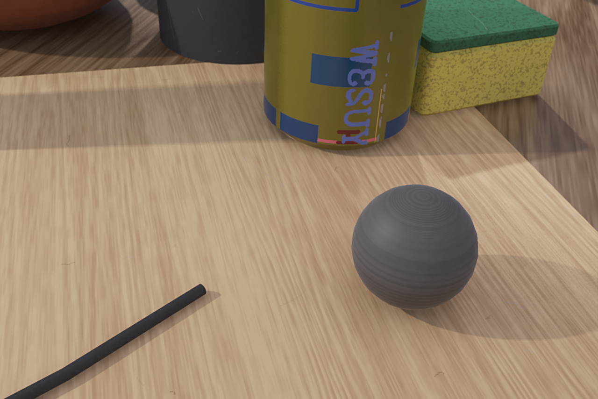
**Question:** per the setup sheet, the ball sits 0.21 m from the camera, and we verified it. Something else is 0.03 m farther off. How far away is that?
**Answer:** Going by the figure you gave, it's 0.24 m.

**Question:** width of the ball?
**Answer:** 0.041 m

